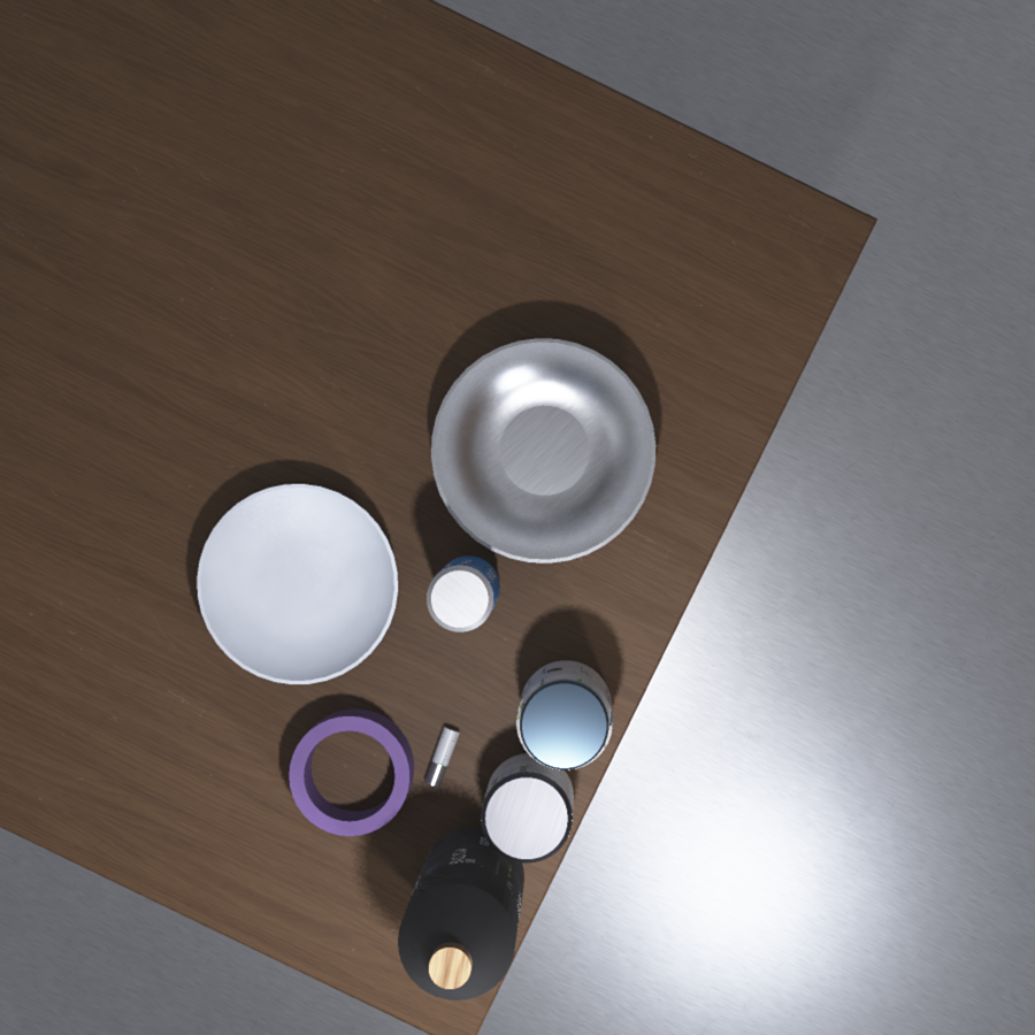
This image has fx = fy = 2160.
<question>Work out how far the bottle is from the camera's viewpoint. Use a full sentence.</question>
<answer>The camera sees the bottle at a depth of 1.58 metres.</answer>
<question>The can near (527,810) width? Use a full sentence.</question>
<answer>Measured across, the can near (527,810) comes to 0.07 metres.</answer>
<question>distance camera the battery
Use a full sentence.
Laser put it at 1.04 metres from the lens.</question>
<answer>In camera coordinates, the battery has a depth of 1.04 metres.</answer>
